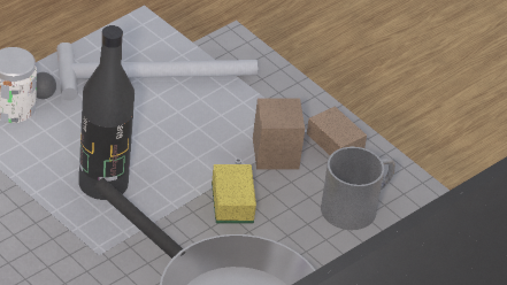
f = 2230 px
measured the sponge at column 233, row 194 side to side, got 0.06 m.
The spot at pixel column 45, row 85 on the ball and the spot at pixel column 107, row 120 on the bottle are 0.26 m apart.
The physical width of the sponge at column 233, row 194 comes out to 0.06 m.
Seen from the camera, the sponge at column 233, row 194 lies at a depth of 3.22 m.
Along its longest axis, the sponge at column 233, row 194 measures 0.09 m.
